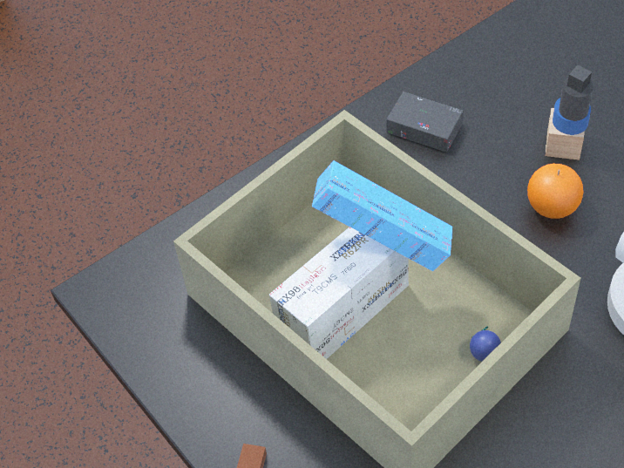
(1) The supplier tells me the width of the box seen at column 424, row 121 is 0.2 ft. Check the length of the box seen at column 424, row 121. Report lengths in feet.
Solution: 0.3 ft
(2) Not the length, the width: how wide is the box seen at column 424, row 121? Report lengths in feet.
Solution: 0.2 ft
